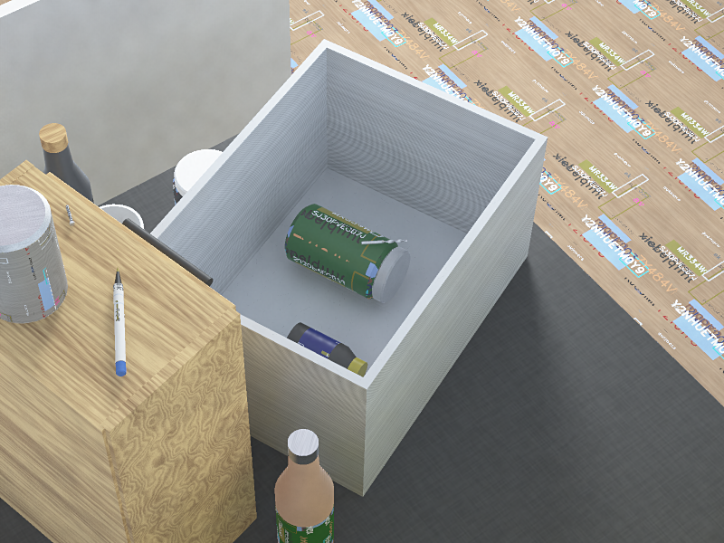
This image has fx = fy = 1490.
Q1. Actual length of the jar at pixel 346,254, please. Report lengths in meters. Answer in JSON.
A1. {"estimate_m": 0.15}

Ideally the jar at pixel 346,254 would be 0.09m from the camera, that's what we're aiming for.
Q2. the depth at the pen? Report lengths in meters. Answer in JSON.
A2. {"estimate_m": 1.31}

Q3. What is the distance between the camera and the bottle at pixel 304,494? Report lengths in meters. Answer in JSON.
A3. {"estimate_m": 1.47}

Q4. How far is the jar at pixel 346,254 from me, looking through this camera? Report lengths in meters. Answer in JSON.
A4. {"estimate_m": 1.77}

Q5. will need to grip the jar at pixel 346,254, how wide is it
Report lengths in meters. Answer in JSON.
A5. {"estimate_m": 0.08}

